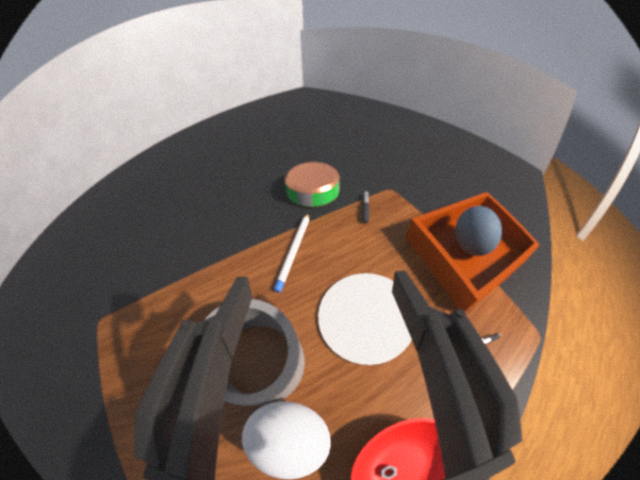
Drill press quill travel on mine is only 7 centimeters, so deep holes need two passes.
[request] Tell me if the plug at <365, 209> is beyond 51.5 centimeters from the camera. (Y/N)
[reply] N
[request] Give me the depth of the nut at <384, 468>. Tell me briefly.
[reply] The distance between the lens and the nut at <384, 468> is 11.8 centimeters.
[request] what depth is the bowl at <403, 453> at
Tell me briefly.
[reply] The distance between the lens and the bowl at <403, 453> is 13 centimeters.
